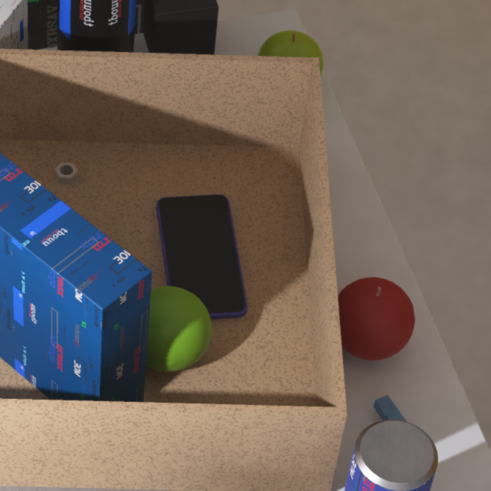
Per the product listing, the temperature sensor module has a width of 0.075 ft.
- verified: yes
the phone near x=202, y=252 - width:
0.2 ft.
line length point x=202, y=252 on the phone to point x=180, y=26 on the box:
0.9 ft.
